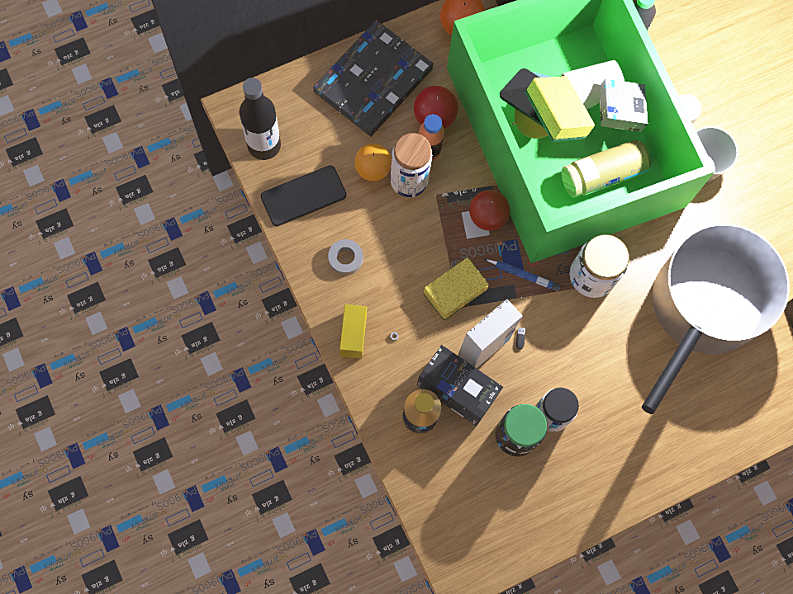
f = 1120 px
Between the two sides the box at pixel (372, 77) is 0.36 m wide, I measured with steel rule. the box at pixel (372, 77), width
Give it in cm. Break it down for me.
Physical span = 36.0 cm (given)
There's nothing to calculate: the width is 36.0 cm.
